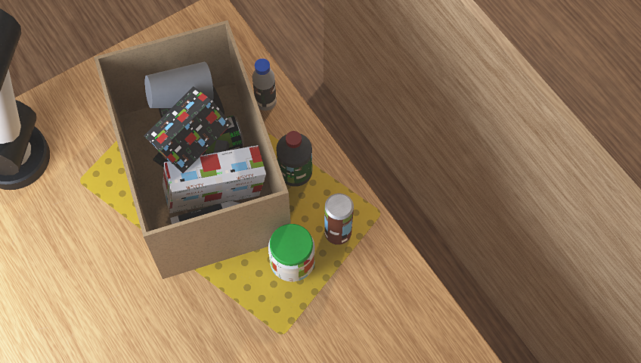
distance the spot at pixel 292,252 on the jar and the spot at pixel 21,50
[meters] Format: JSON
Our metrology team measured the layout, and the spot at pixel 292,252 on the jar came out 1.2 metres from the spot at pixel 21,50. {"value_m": 1.2}
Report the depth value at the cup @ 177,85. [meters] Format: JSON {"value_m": 1.4}
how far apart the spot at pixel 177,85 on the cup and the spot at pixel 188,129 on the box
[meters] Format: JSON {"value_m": 0.08}
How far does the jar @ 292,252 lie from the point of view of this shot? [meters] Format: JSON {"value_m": 1.42}
